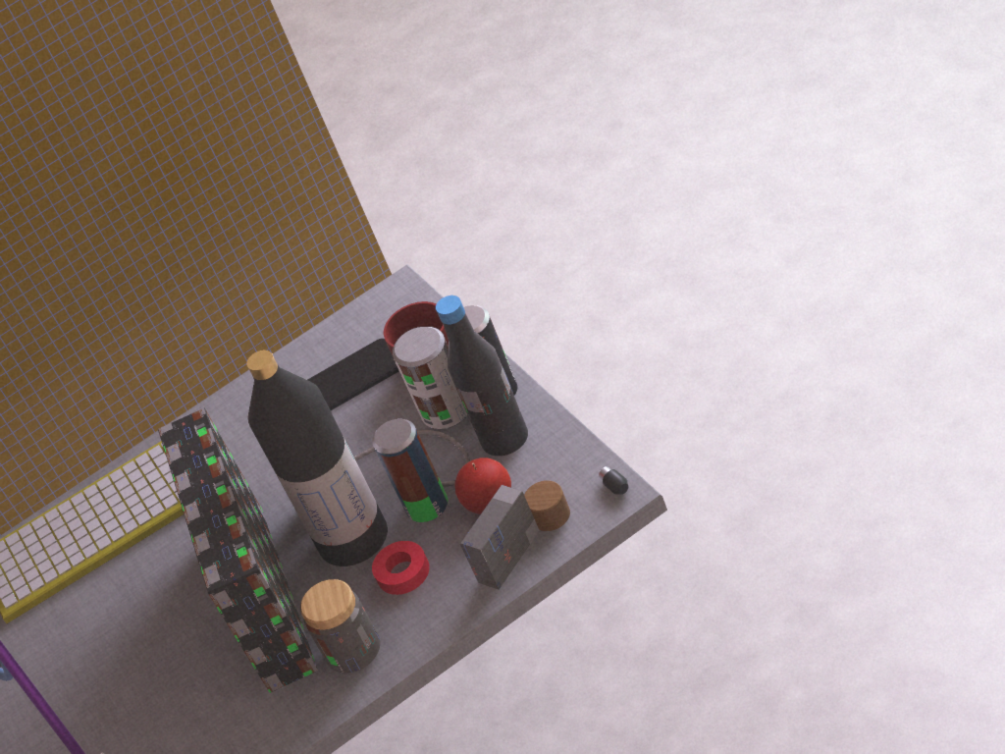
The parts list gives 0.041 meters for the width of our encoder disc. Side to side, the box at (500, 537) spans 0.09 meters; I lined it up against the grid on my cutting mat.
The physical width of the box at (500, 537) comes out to 0.09 meters.
